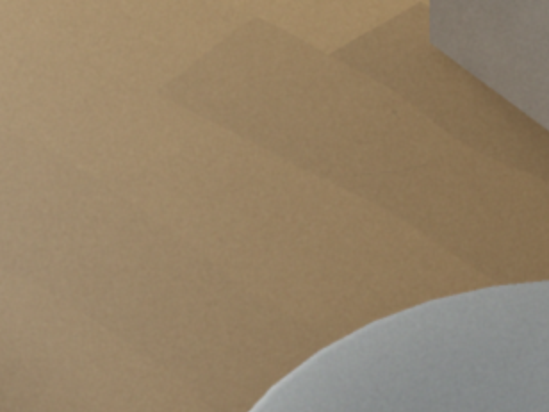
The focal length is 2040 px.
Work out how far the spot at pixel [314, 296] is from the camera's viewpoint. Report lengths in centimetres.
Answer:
73.4 cm
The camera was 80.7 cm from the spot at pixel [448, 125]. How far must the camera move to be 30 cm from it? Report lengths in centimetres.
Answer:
50.7 cm
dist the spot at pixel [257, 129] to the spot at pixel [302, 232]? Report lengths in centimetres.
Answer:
6.6 cm
